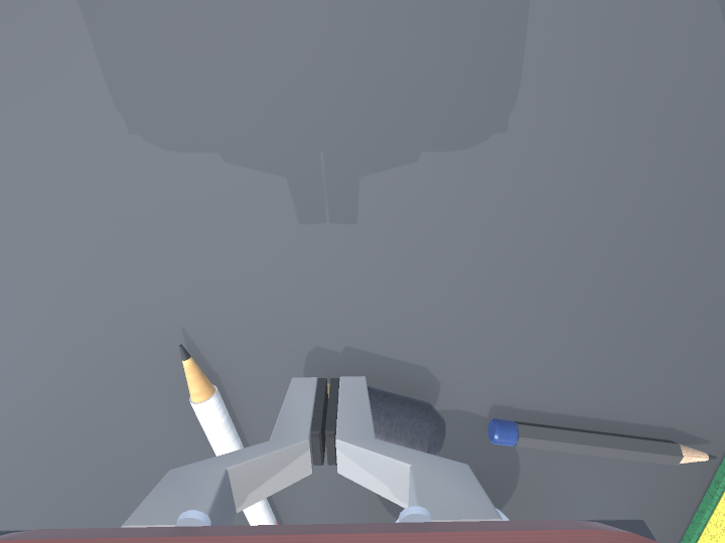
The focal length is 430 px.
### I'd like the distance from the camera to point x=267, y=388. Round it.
18 cm.

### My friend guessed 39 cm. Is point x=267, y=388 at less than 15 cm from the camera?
Nope.

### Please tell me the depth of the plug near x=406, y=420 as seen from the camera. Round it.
16 cm.

